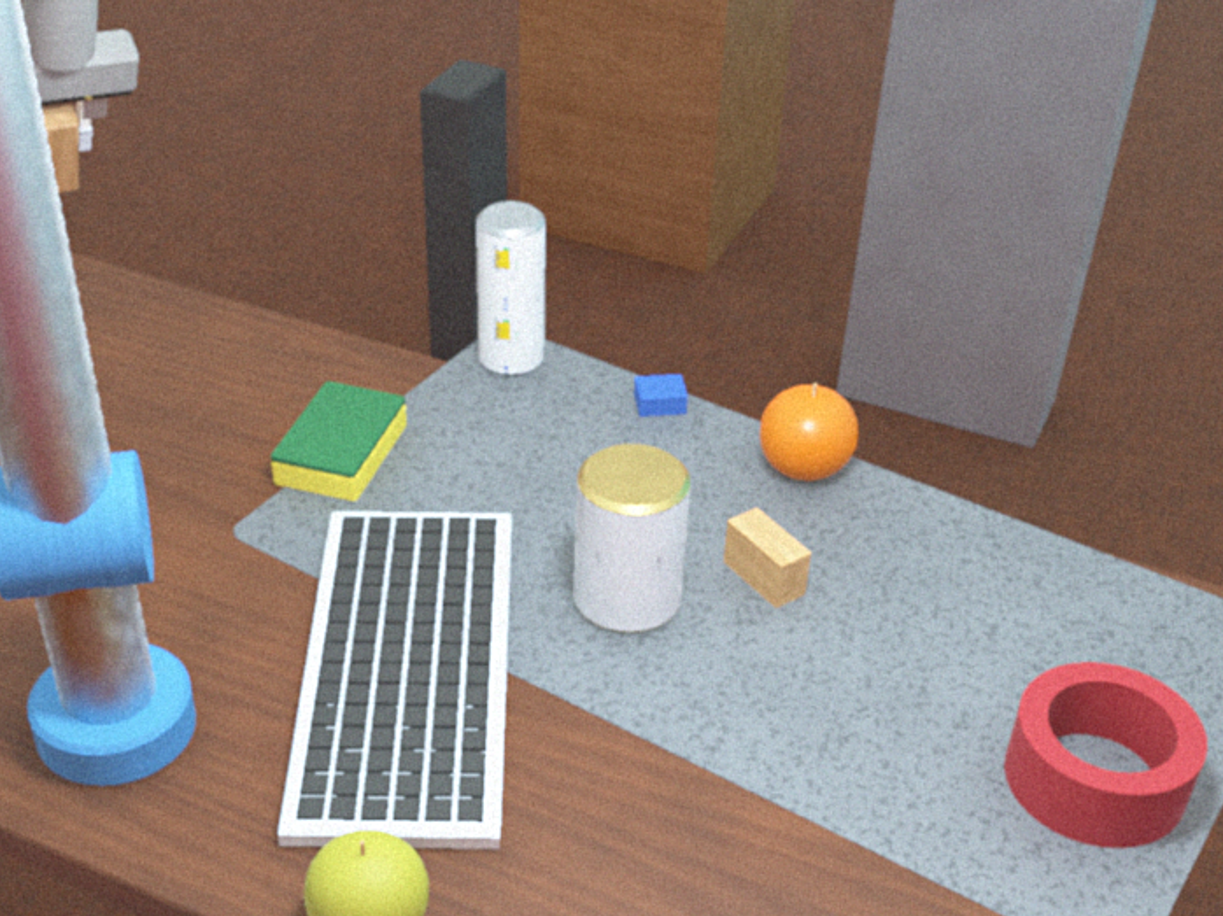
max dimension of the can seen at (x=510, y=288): 14 centimeters
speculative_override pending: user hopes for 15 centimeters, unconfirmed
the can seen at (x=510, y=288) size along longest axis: 14 centimeters
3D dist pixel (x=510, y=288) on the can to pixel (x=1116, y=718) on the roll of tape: 55.8 centimeters
